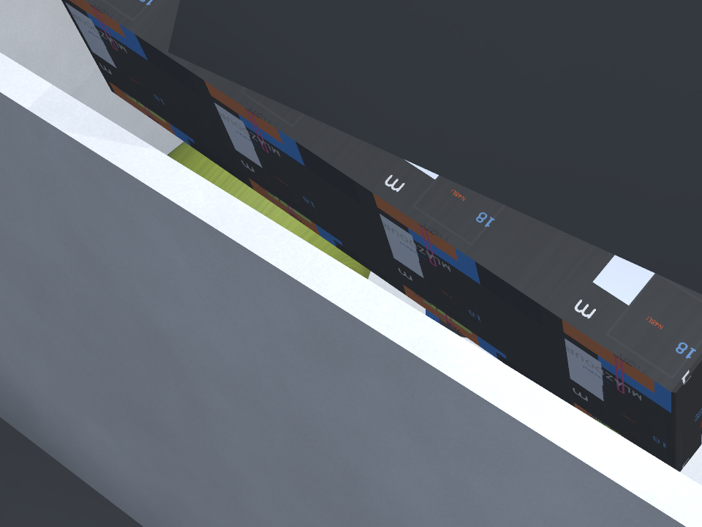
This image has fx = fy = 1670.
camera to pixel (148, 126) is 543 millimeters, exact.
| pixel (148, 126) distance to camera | 543 millimeters |
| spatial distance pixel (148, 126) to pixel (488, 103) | 209 millimeters |
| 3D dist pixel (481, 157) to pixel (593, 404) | 76 millimeters |
